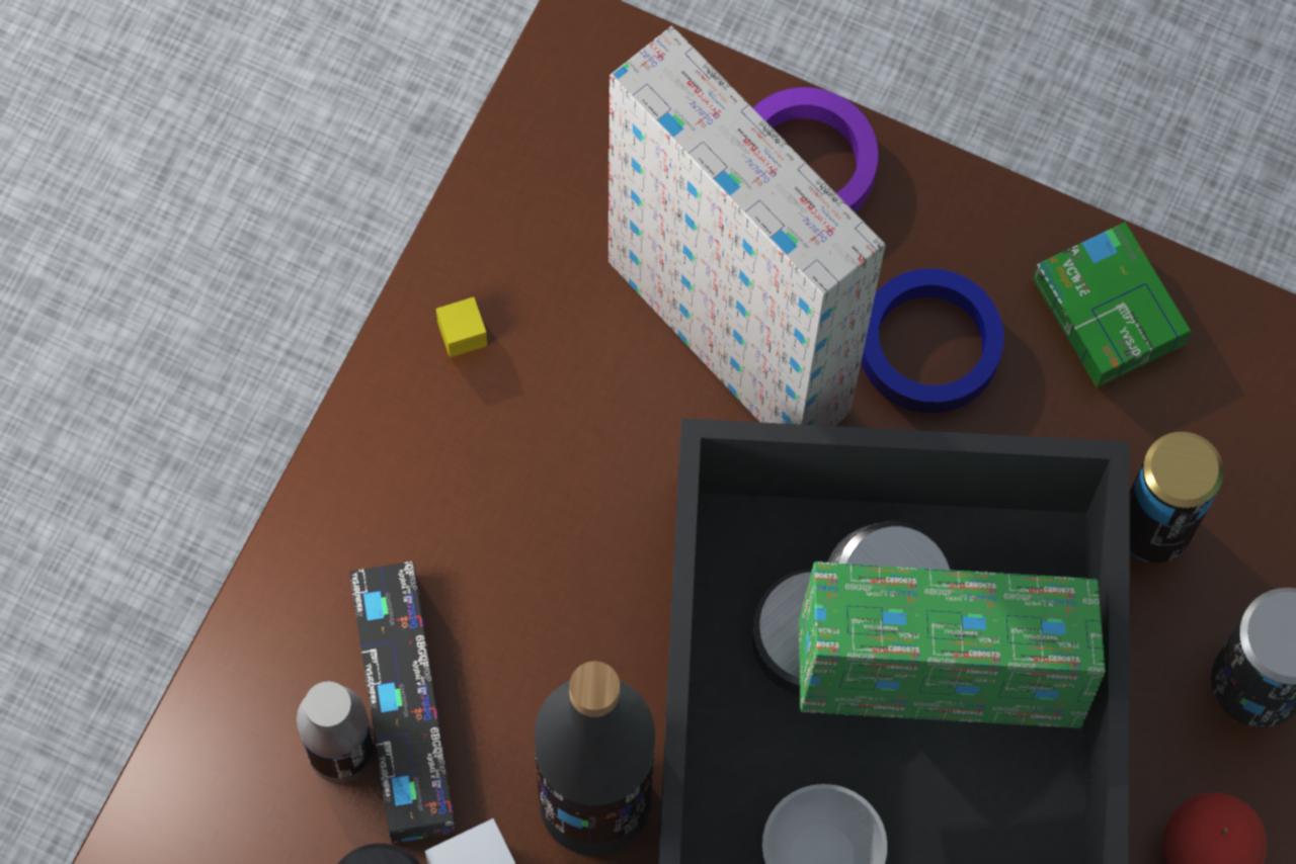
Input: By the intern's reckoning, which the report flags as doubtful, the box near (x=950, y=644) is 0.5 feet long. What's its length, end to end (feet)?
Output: 0.6 feet or so.
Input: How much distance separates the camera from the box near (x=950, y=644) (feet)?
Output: It's 7.2 feet away.
